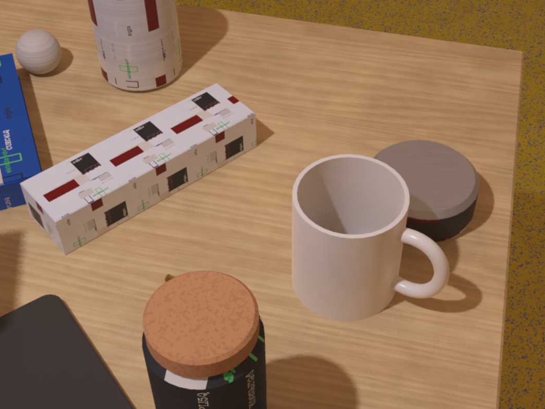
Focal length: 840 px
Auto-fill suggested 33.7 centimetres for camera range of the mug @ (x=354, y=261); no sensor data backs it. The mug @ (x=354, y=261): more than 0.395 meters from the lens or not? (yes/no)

yes

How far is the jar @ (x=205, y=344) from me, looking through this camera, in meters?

0.417 meters

